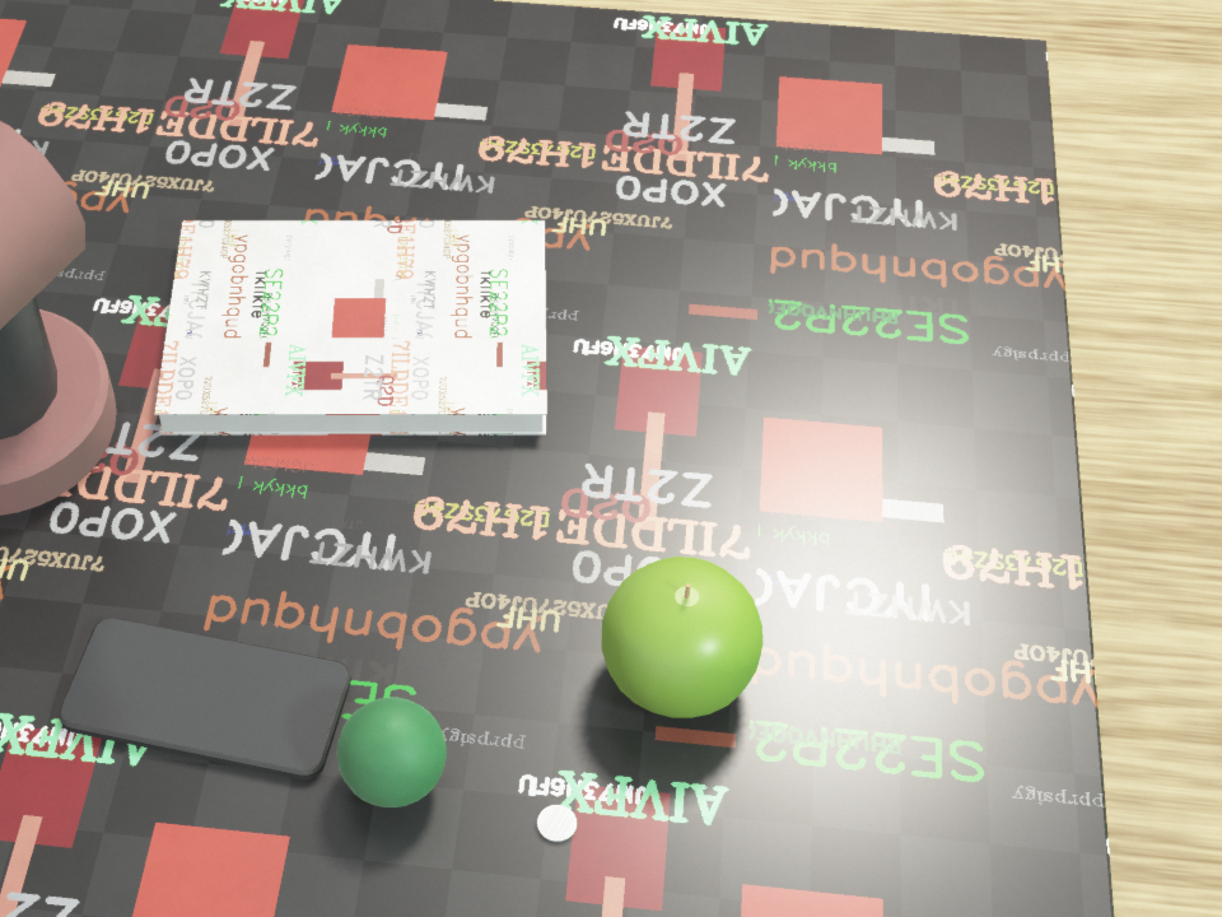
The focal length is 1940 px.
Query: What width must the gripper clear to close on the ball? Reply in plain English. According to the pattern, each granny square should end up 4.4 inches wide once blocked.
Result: I'd say 2.1 inches.
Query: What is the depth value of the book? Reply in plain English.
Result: Roughly 45.1 inches from the viewpoint.
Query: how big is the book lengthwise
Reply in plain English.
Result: Estimated 8.8 inches.
